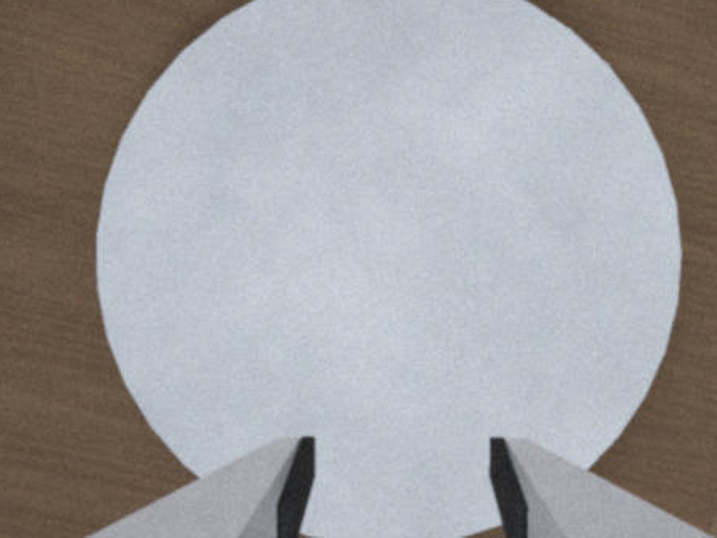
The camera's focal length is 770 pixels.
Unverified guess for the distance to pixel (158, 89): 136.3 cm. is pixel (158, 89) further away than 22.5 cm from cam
yes
